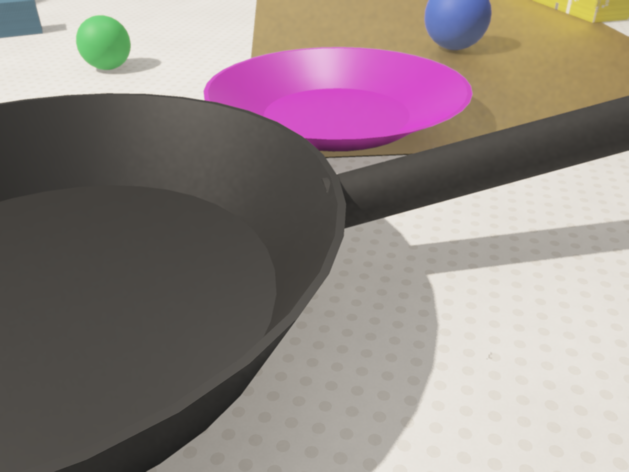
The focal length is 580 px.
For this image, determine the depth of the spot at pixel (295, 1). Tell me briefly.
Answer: Roughly 69.2 cm.
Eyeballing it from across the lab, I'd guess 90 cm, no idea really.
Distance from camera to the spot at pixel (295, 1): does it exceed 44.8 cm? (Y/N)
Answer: Y
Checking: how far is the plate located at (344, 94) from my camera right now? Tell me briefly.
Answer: About 41.7 cm.
